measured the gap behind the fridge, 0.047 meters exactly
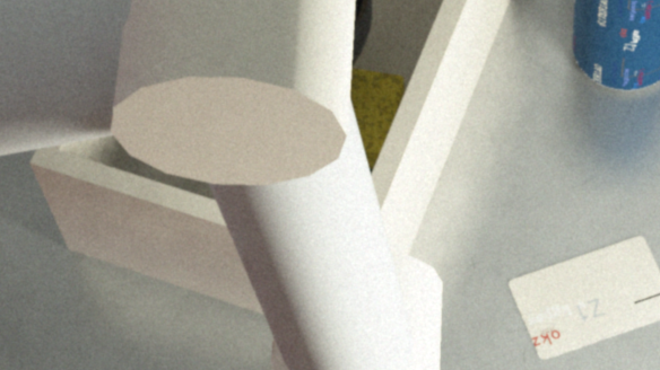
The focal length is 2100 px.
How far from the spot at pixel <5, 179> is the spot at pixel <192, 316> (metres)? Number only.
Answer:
0.157
